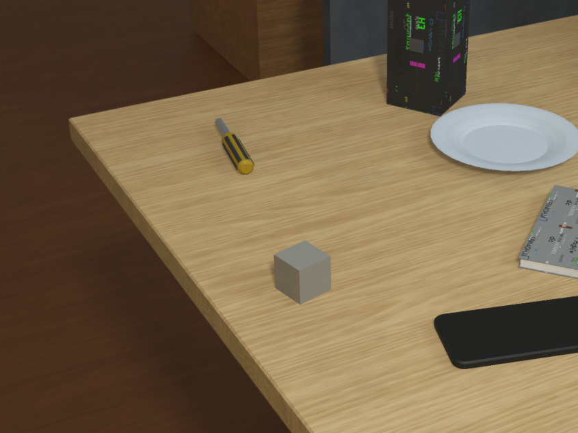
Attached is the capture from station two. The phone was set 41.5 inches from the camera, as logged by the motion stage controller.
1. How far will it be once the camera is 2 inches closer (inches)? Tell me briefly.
It works out to 39.5 inches.
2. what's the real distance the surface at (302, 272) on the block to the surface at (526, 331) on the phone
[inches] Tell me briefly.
It comes to 8 inches.
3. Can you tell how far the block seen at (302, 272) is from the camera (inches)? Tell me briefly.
That's 42.5 inches.
